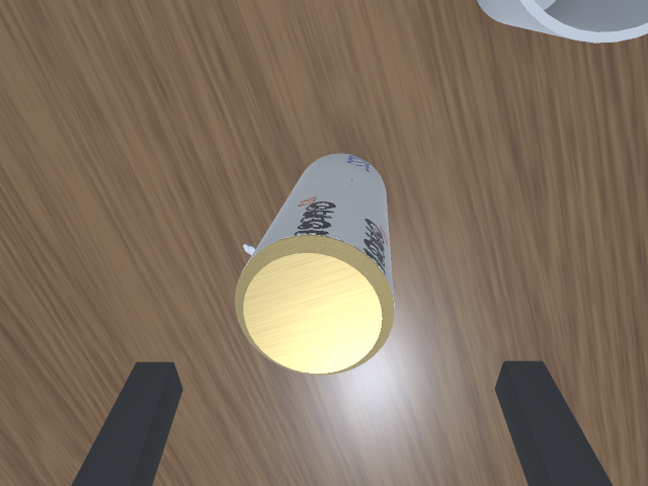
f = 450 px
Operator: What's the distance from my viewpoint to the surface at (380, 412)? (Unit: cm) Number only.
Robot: 32.7
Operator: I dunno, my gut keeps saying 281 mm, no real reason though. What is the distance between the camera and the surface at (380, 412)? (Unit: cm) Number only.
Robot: 32.7
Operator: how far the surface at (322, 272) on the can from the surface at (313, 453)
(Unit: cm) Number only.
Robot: 26.3
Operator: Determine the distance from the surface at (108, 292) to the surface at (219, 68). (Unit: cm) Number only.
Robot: 17.3
